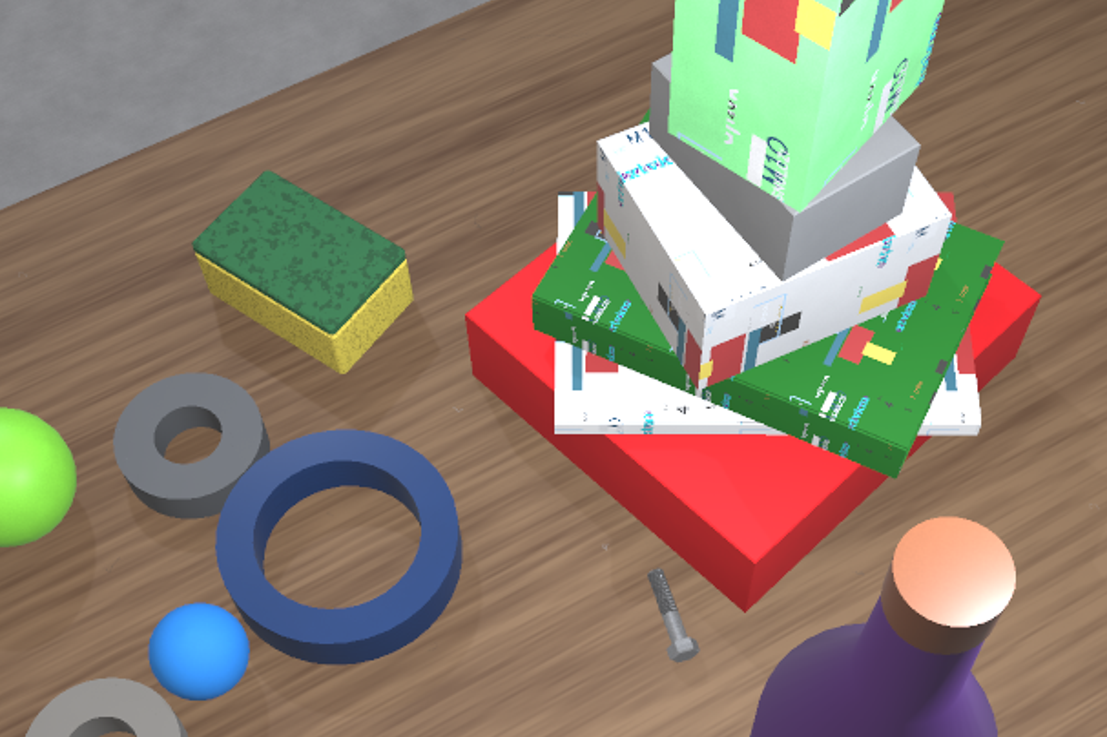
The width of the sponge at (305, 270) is 66 millimeters.
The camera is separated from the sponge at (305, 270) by 729 millimeters.
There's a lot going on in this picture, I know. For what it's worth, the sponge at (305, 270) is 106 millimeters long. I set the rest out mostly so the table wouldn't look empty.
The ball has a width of 45 millimeters.
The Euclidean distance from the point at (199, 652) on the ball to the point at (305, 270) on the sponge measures 219 millimeters.
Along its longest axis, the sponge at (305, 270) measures 106 millimeters.
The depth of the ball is 698 millimeters.
